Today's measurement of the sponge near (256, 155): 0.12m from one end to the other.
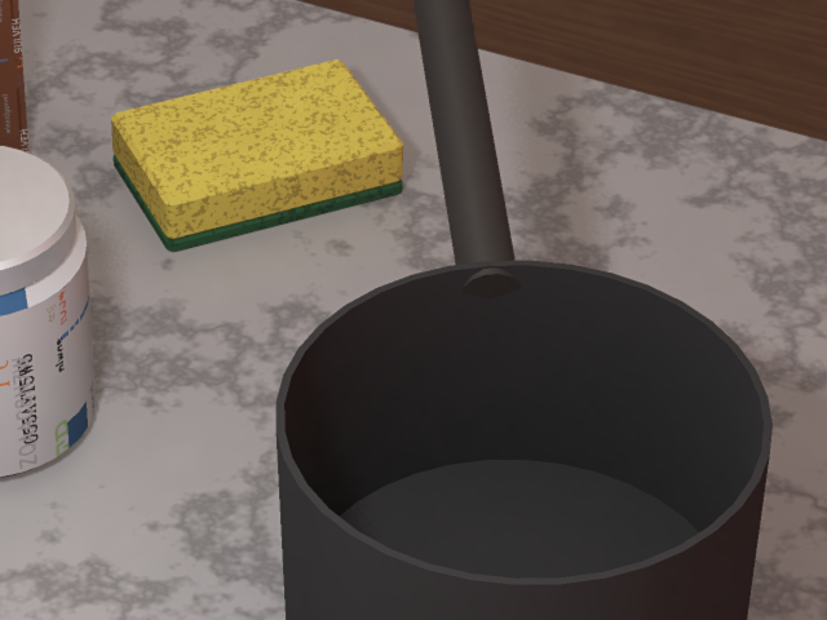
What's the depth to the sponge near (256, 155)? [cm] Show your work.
Real size = 12.0 cm (as stated)
Edges: (127, 186), (387, 122)
Size in the image = sqrt((387 - 127)^2 + (186 - 122)^2) = 268 px
Focal length ≈ 3500 px
Distance = focal length * real size / size in the image = 3500 * 12.0 / 268 = 156.7 cm
